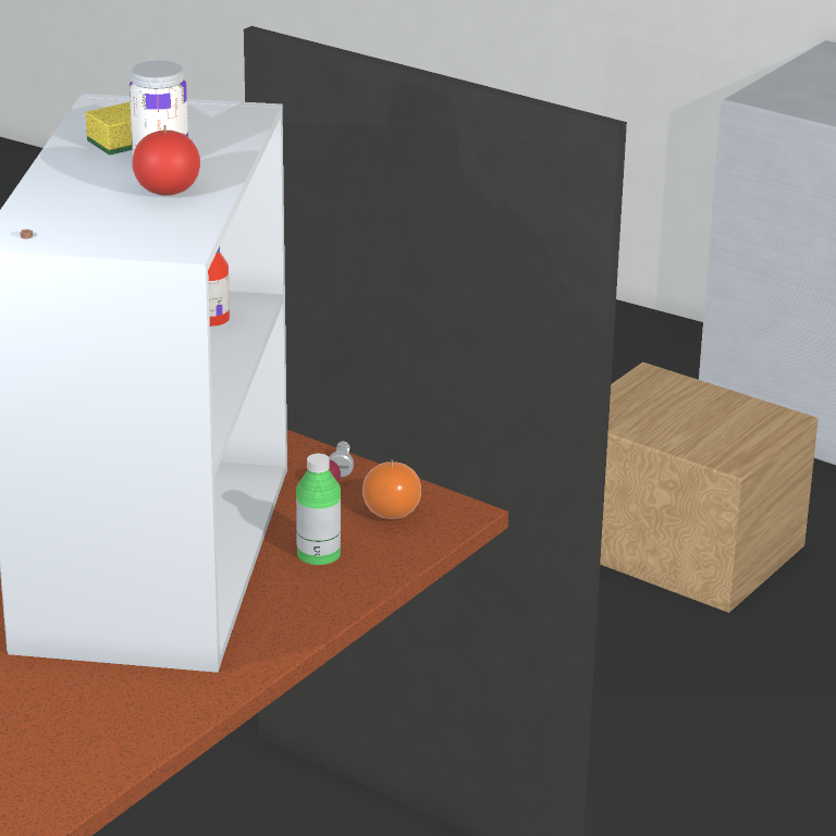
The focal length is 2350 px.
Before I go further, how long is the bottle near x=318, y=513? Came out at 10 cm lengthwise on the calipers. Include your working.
Physical span = 10.0 cm (as stated)
Answer: 10.0 cm
